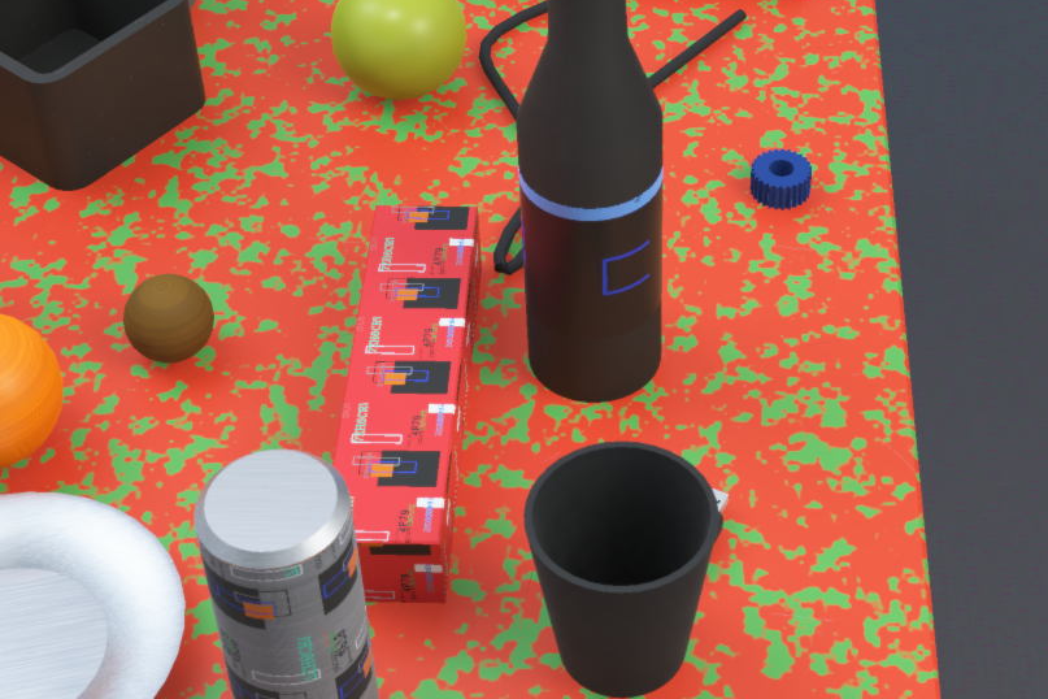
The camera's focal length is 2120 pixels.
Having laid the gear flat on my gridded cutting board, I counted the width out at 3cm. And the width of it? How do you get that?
Real size = 3.0 cm (as stated)
Answer: 3.0 cm
